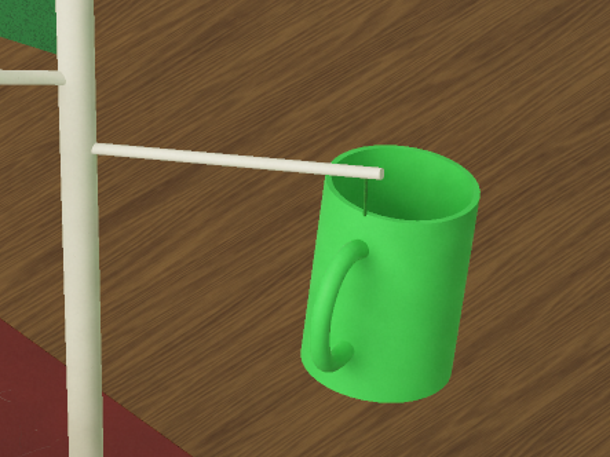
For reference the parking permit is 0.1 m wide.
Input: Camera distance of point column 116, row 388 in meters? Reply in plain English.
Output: 3.56 m or so.
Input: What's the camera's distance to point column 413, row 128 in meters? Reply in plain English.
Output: That's 3.83 m.
